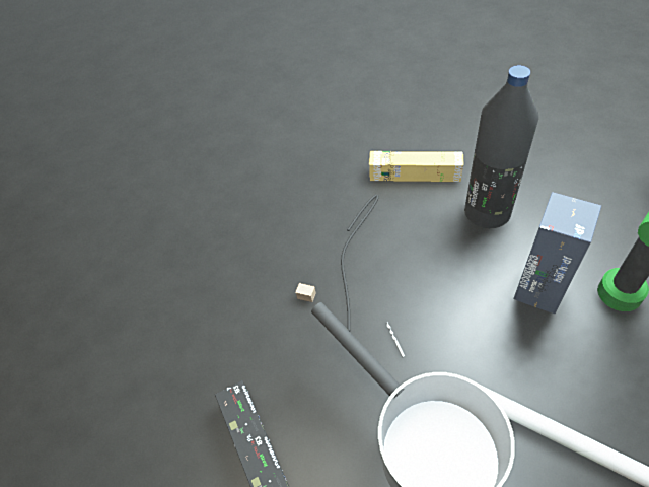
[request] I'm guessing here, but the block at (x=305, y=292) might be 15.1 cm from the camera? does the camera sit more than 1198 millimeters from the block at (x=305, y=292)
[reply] No.
